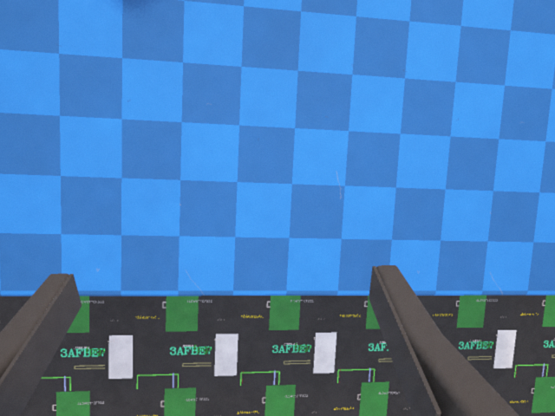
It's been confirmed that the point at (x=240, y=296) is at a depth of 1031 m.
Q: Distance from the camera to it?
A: I think there's been a mix-up: it looks like 1031 millimetres, not 1031 m.
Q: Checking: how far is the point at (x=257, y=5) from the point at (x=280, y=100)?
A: ~68 millimetres
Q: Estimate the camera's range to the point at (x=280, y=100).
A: ~312 millimetres
